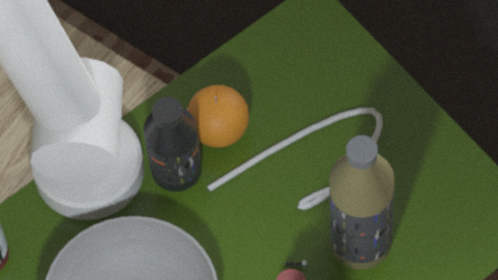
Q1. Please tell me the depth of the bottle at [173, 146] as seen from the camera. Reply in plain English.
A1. Estimated at 2.15 metres.

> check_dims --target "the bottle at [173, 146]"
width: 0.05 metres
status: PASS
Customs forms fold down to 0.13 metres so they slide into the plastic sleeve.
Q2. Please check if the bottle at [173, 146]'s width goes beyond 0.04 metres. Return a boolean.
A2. true

